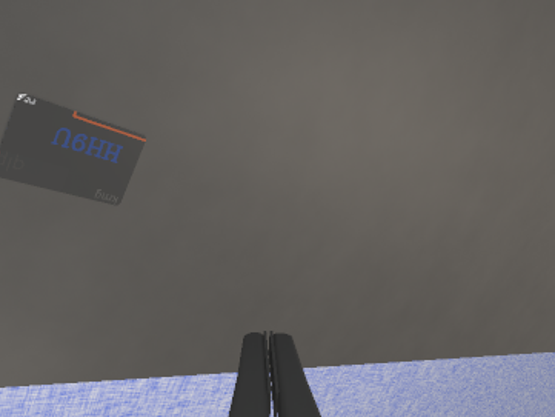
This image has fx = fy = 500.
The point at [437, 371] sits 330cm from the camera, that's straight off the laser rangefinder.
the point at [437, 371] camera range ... 330cm
